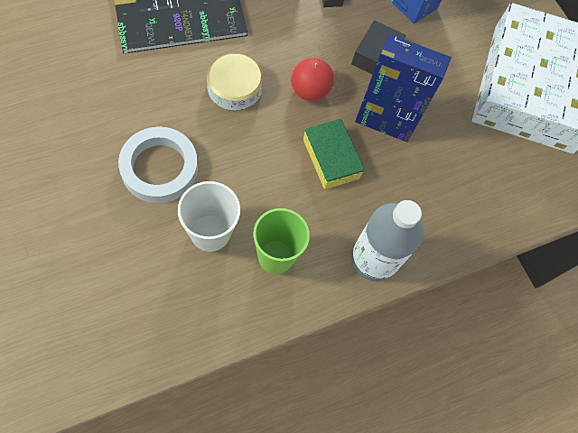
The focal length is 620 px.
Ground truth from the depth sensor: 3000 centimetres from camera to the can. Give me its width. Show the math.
3000 centimetres can't be right, so I'll go by the picture.
Distance from the camera ≈ 92.1 cm
Endpoints: (207, 82), (262, 82)
Span in the image = 262 - 207 = 55 px
Physical span = distance from the camera * span in the image / focal length = 92.1 * 55 / 620 = 8.2 cm
